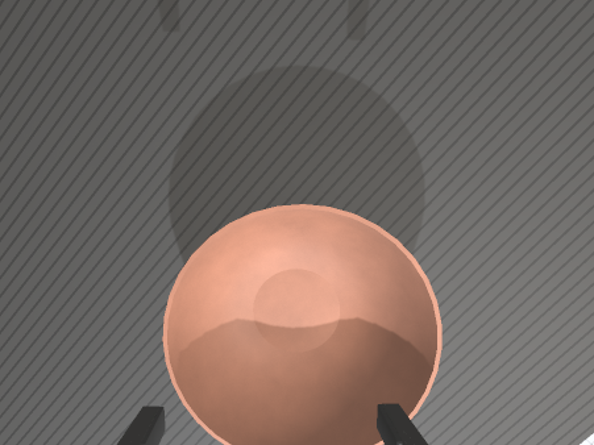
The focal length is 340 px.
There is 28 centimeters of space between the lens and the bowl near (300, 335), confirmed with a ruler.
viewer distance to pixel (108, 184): 27 centimeters.
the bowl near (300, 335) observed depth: 28 centimeters.
